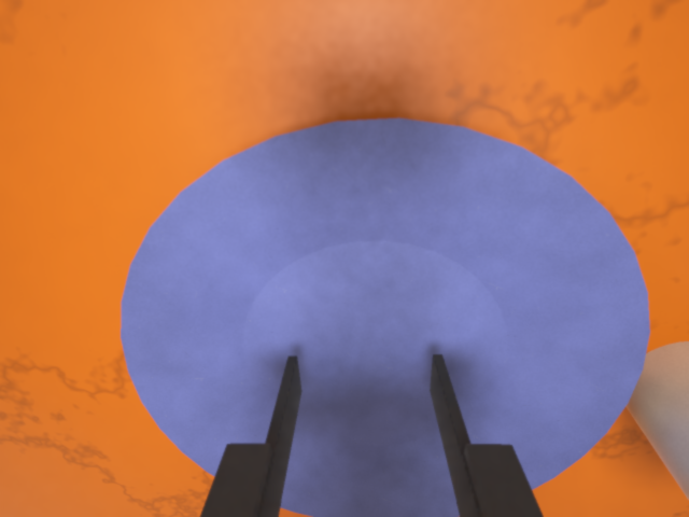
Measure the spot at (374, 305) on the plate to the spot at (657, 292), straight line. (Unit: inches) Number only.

4.8

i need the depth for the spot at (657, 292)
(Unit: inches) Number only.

5.9

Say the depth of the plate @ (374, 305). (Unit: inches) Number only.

6.1

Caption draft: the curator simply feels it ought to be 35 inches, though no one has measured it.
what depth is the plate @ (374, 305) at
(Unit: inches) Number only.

6.1

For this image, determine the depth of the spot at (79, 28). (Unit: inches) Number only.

4.5

